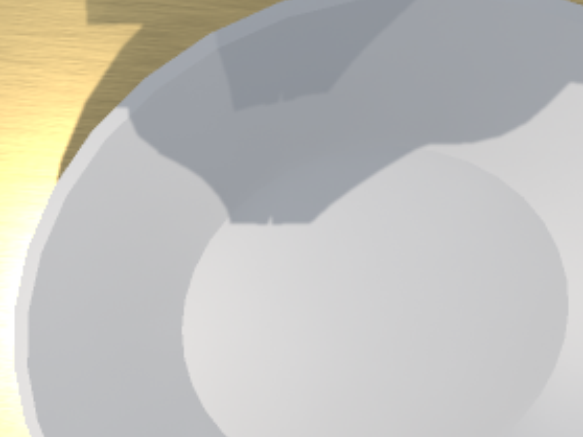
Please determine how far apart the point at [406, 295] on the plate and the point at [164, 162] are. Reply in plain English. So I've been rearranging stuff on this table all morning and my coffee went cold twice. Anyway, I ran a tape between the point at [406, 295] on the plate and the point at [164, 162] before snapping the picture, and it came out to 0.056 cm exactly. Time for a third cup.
That 0.056 cm doesn't fit this picture. I'd estimate 6.8 cm.
